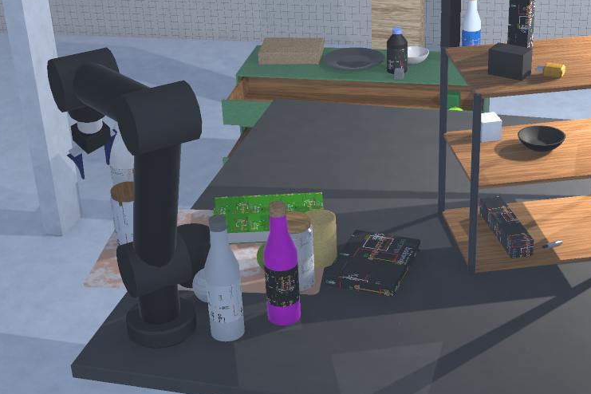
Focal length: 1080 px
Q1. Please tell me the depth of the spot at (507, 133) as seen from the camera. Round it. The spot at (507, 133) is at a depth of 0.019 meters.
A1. It looks closer to 2.2 meters, so I'd double-check that 0.019 meters.

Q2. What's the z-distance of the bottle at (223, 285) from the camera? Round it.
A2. 1.8 meters.

